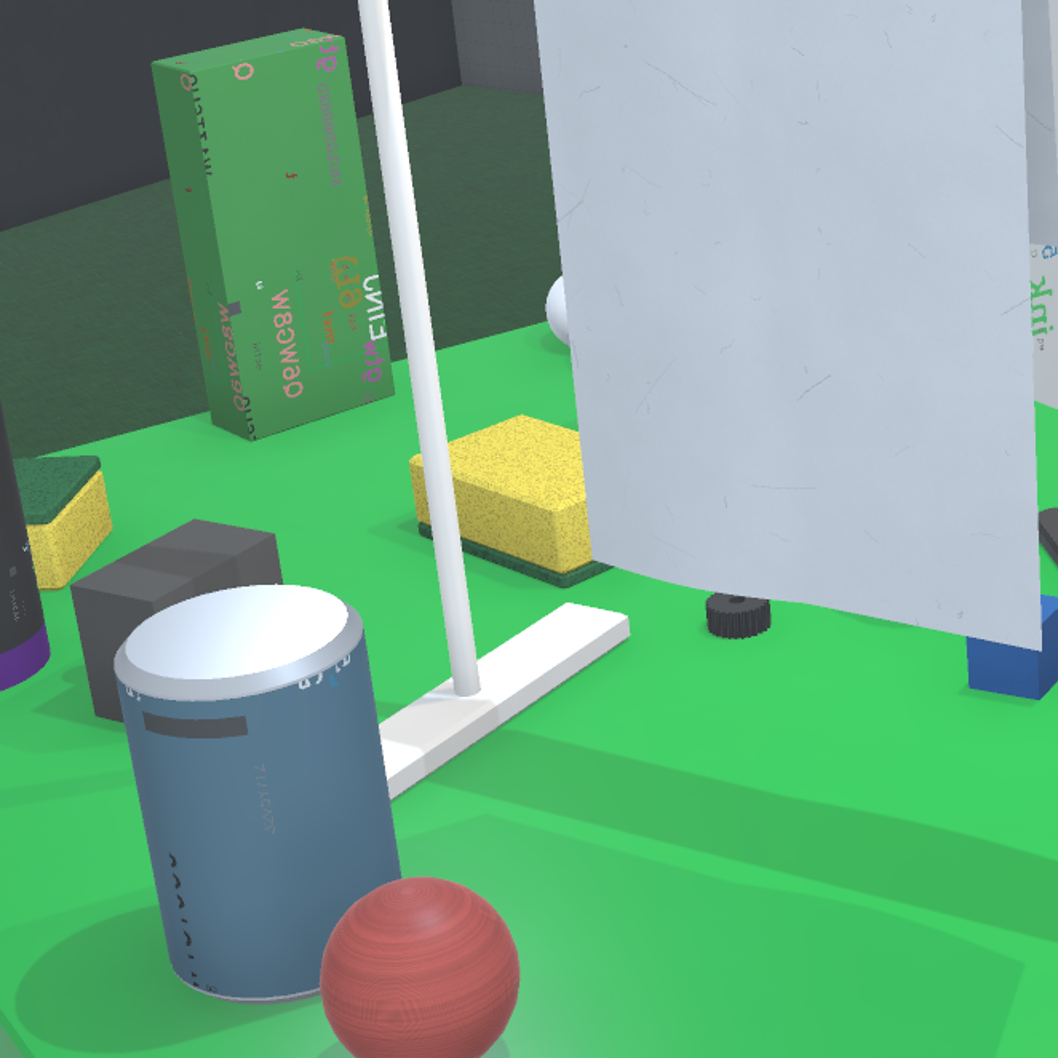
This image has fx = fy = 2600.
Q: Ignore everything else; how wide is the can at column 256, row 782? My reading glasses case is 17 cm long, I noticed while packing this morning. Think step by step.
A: Distance from the camera ~ 78.2 cm
Endpoints: (143, 813), (386, 775)
Span in the image = sqrt((386 - 143)**2 + (813 - 775)**2) = 246 px
Actual span = distance from the camera * span in the image / focal length = 78.2 * 246 / 2600 = 7.4 cm
